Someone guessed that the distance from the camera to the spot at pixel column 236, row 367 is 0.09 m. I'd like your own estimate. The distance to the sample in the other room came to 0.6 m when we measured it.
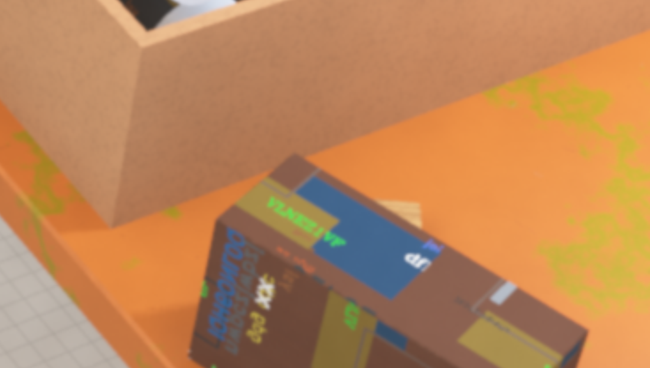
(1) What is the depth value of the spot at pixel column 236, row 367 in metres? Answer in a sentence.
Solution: The range from the camera to the spot at pixel column 236, row 367 is 1.3 m.
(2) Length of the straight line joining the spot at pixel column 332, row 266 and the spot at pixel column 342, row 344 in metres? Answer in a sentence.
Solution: From the spot at pixel column 332, row 266 to the spot at pixel column 342, row 344 it is 0.04 m.
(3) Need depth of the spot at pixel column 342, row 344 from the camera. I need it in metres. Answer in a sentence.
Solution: The z-distance from the camera to the spot at pixel column 342, row 344 is 1.25 m.
